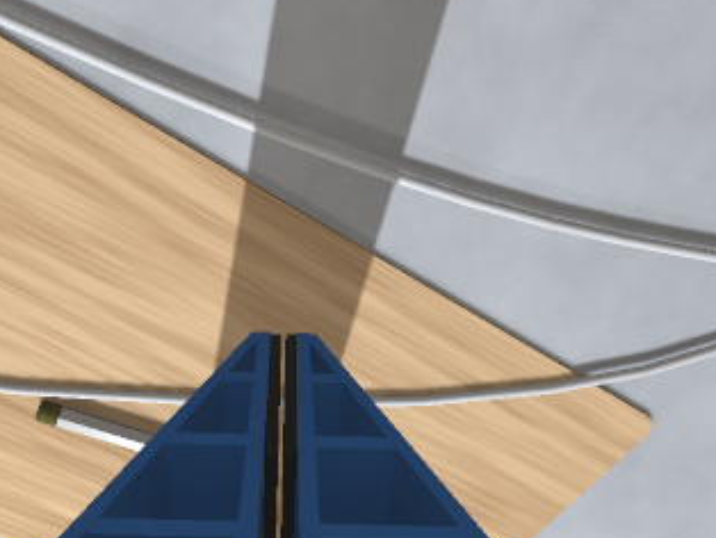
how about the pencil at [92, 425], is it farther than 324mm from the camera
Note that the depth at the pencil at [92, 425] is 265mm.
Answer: no
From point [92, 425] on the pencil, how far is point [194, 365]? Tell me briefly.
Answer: 46mm
